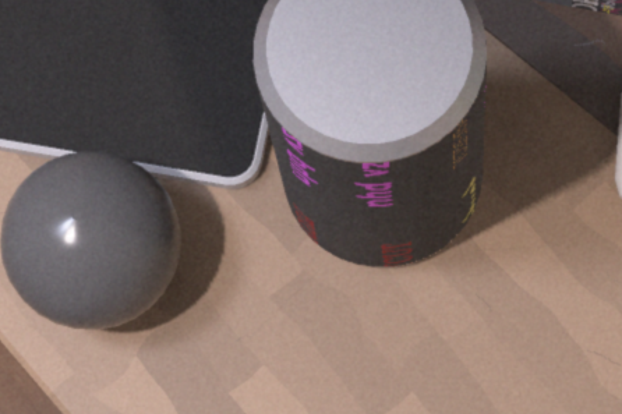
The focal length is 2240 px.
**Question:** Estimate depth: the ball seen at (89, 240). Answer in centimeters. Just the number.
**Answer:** 68.6

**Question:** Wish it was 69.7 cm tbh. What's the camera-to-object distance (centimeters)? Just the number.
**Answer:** 68.6

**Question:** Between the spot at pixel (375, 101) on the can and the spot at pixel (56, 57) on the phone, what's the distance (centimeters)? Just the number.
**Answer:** 16.9

